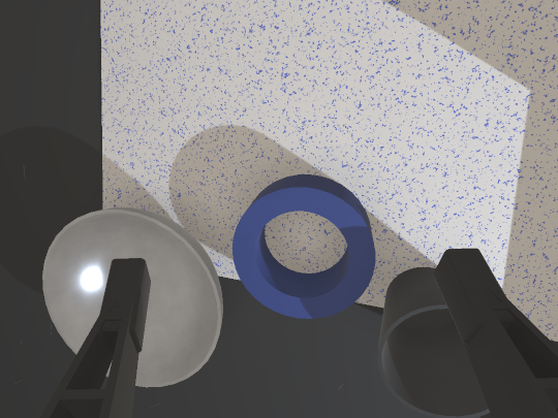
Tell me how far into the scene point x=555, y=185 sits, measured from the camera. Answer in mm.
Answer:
Maybe 356 mm.
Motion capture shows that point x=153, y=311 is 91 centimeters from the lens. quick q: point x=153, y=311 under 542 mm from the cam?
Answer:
nope
